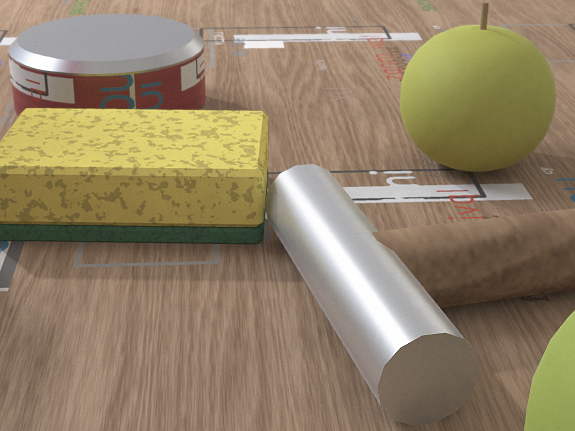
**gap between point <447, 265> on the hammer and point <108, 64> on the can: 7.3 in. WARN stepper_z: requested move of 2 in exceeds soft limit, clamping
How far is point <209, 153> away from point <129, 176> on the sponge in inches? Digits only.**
1.1

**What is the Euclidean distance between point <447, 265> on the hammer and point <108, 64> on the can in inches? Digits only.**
7.3

